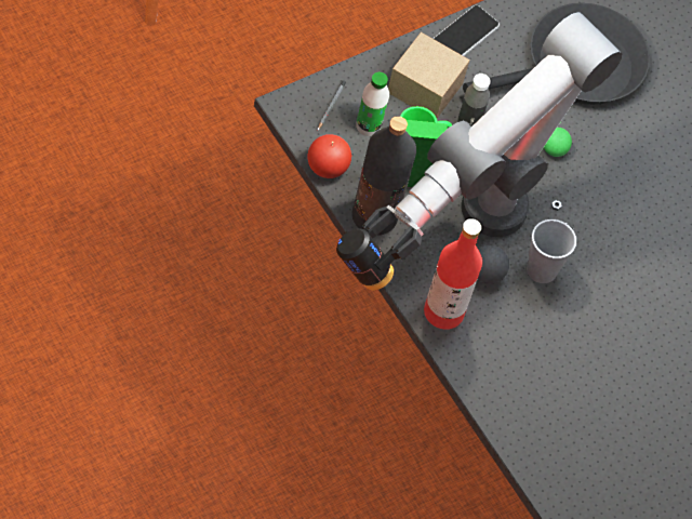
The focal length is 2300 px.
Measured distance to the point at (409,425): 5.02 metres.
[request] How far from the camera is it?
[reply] 5.02 metres
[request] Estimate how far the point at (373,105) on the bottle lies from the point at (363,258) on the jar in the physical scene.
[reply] Approx. 0.42 metres
